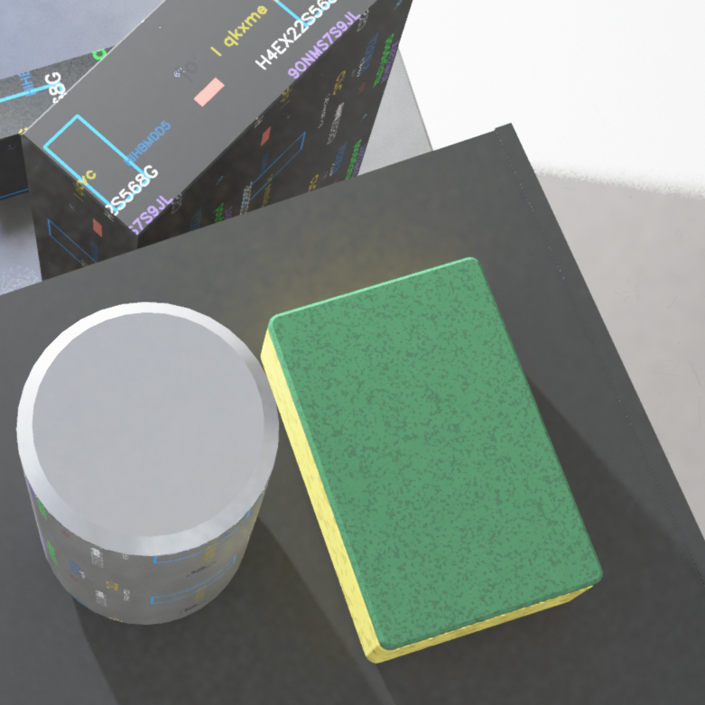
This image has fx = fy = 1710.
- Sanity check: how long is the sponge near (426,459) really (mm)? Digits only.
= 109
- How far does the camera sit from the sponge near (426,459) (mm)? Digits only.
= 513
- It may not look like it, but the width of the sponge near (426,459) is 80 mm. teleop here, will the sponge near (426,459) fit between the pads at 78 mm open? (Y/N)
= N
